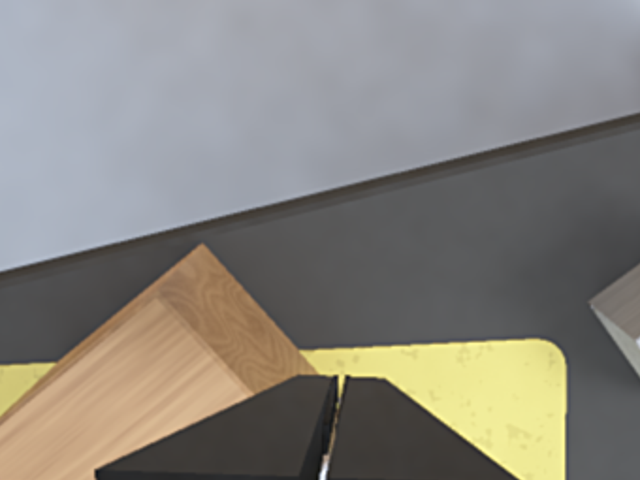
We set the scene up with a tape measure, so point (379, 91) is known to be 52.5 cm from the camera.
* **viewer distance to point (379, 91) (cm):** 52.5
